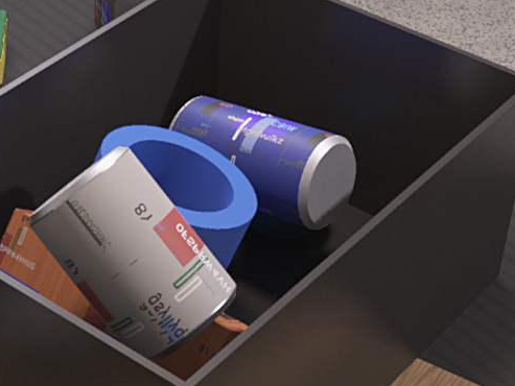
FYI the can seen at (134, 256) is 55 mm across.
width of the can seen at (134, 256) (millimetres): 55
